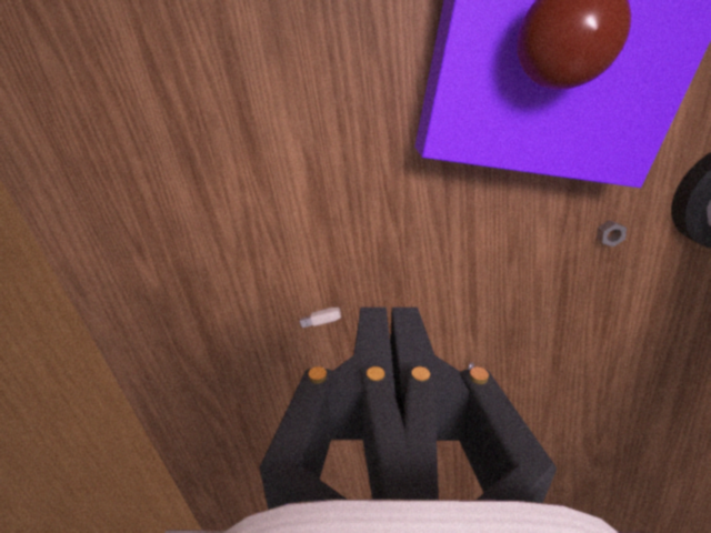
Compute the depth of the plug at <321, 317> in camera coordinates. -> 38.5 centimeters
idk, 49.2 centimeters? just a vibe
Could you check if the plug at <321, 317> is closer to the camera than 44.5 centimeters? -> Yes
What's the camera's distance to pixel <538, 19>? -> 21.2 centimeters
